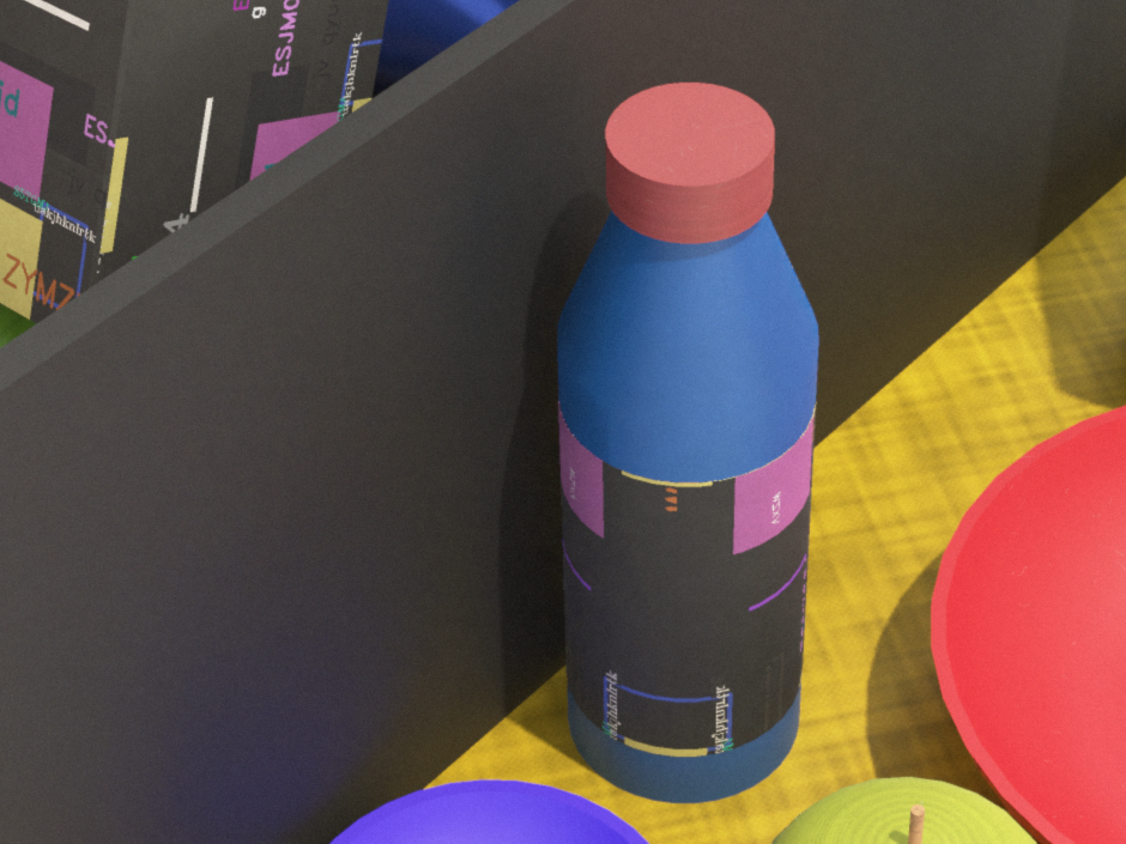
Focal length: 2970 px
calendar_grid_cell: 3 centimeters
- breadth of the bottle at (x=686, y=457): 5 centimeters
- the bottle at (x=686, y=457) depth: 55 centimeters
